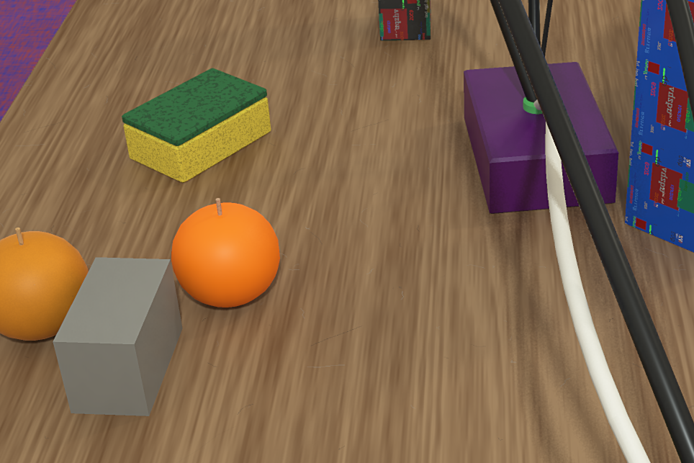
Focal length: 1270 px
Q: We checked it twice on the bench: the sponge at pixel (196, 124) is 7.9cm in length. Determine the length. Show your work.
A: Actual size ≈ 7.9 cm (your figure)
No estimate is needed, so the answer is 7.9 cm.
